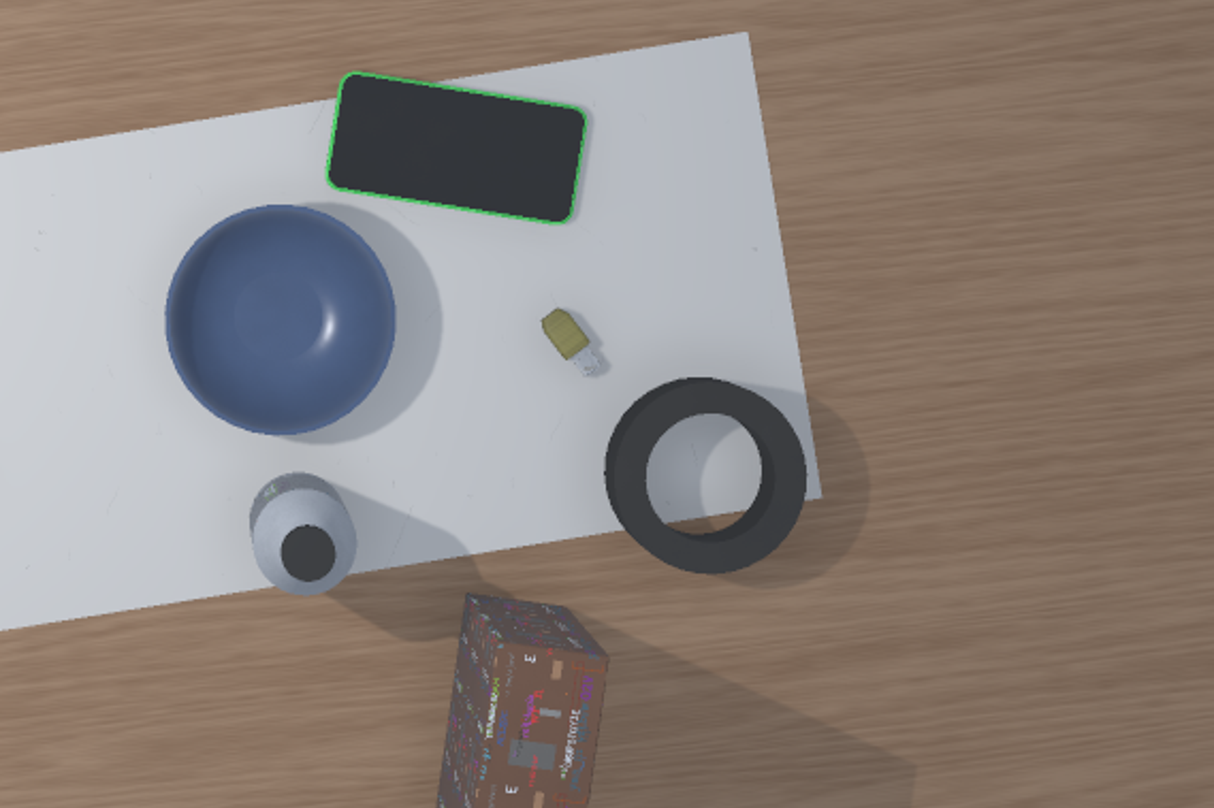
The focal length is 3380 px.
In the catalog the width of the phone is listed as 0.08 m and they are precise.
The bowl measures 0.15 m across.
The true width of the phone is 0.08 m.
